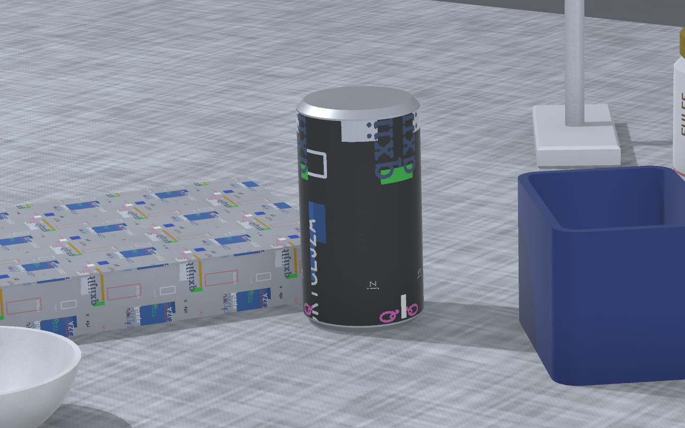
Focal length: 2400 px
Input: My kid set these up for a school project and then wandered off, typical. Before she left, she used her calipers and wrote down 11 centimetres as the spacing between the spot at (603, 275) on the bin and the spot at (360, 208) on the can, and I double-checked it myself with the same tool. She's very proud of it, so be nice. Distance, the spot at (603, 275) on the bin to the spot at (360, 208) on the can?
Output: 11 centimetres
